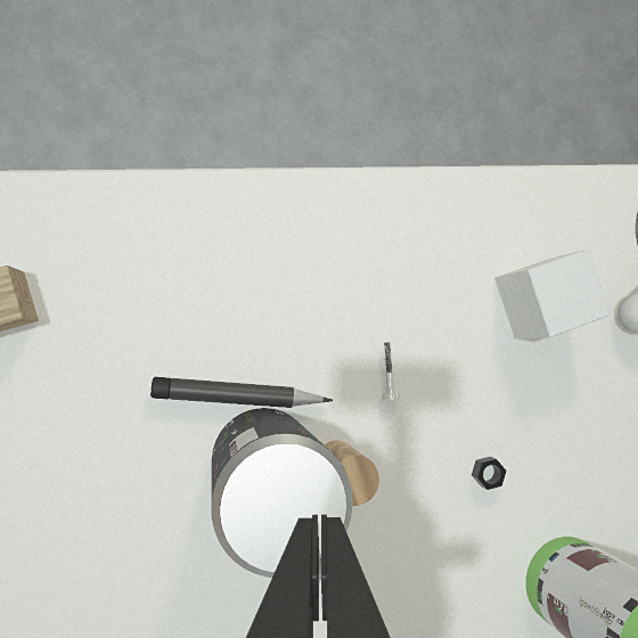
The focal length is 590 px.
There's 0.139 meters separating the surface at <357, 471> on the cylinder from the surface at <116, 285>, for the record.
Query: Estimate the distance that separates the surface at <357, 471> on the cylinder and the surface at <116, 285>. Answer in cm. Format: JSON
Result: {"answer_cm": 13.9}
